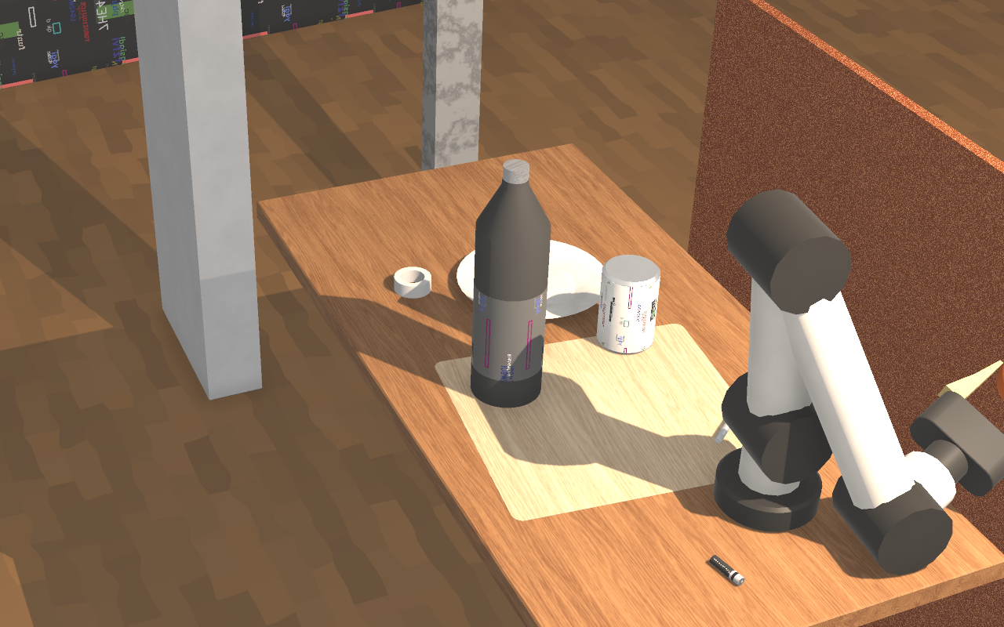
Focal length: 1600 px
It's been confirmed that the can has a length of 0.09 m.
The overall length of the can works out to 0.09 m.
